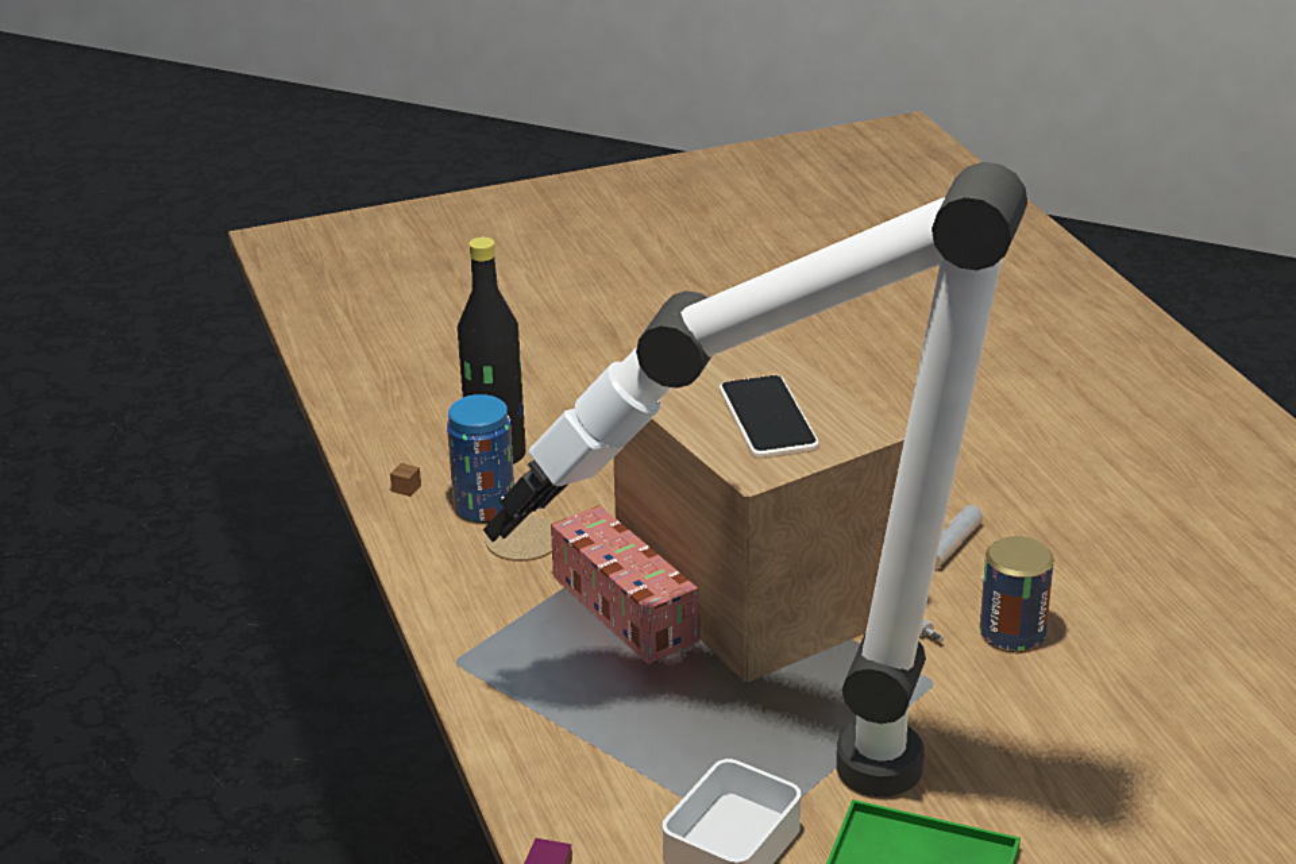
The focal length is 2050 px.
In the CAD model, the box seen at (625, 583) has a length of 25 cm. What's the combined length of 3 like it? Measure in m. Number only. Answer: 0.75
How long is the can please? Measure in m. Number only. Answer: 0.15
